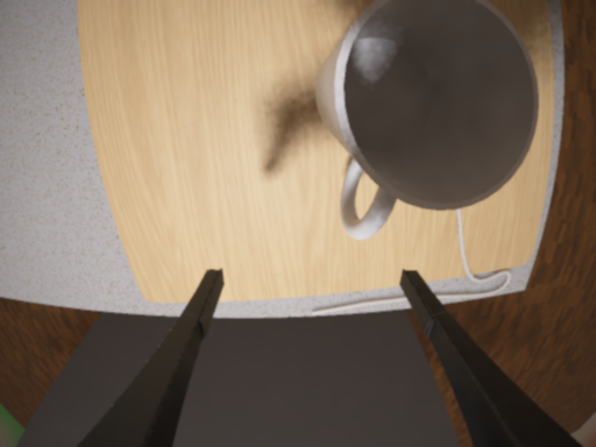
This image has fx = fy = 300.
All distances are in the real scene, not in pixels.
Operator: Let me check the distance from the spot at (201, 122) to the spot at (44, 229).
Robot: 215 mm.
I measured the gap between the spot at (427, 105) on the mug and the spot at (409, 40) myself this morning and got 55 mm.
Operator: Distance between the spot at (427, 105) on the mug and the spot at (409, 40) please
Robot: 55 mm.
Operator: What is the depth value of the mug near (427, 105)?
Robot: 207 mm.
